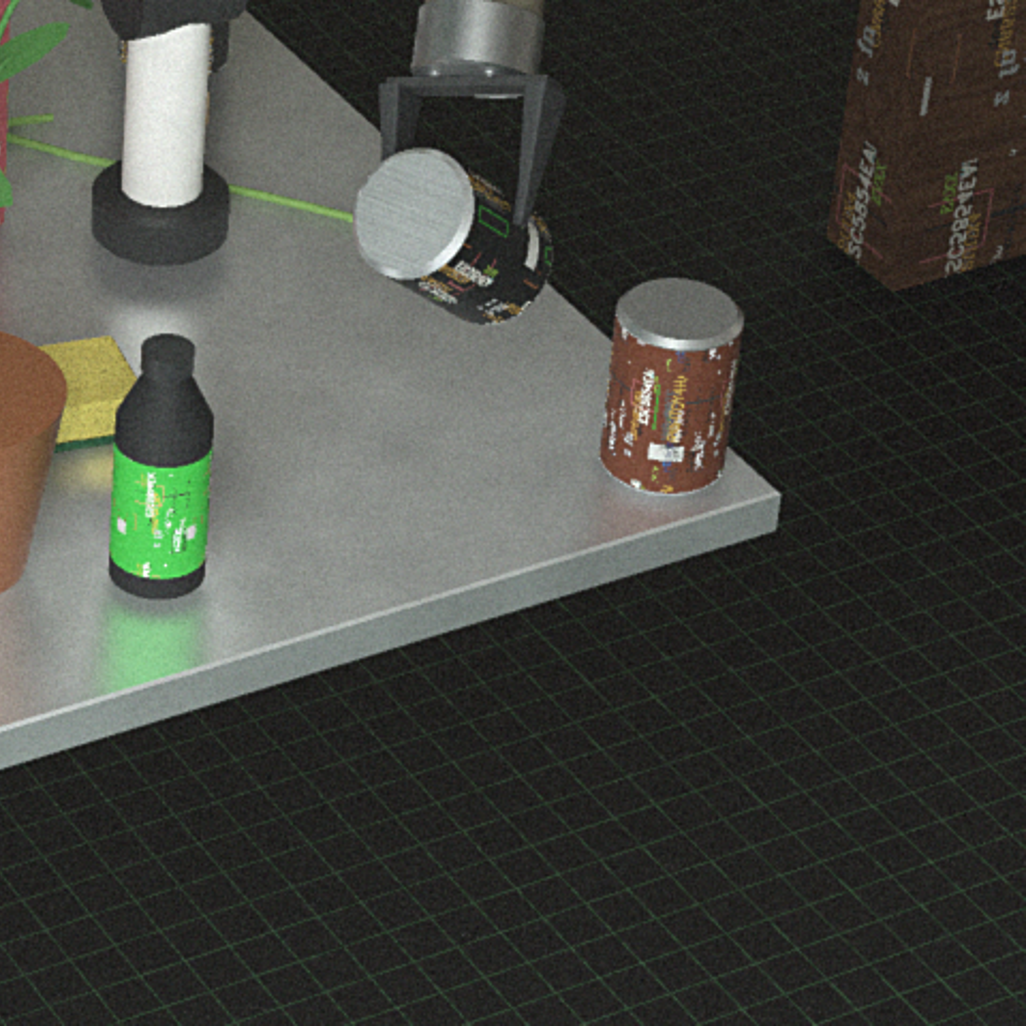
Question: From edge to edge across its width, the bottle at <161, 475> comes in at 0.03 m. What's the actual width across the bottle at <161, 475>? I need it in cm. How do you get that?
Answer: Real size = 3.0 cm (from the question)
No estimate is needed, so the answer is 3.0 cm.
